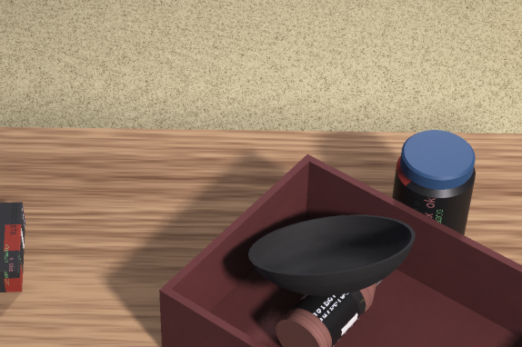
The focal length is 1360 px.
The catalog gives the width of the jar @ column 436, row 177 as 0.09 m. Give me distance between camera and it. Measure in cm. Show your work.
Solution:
True size ≈ 9.0 cm (your figure)
Opposite edges: (396, 171), (473, 186)
Size in the image = √((473 - 396)² + (186 - 171)²) = 78 px
Distance from the camera = focal length × true size / size in the image = 1360 × 9.0 / 78 = 156.9 cm
